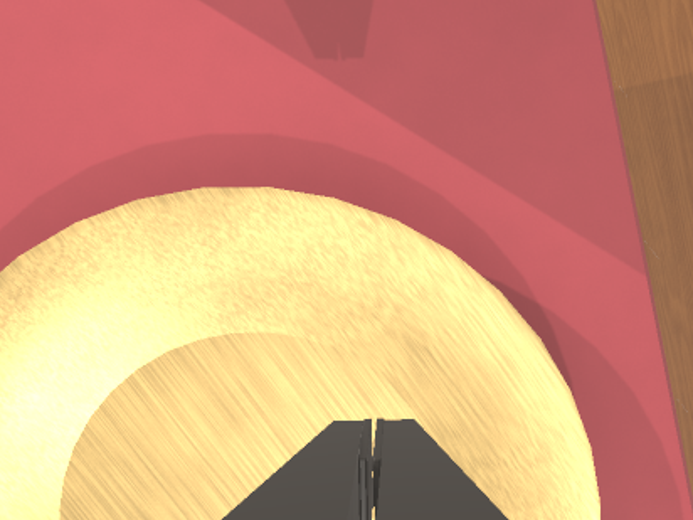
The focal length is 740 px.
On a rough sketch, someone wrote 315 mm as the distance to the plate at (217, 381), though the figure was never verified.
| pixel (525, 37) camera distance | 256 mm |
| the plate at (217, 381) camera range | 270 mm |
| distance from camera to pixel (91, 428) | 274 mm |
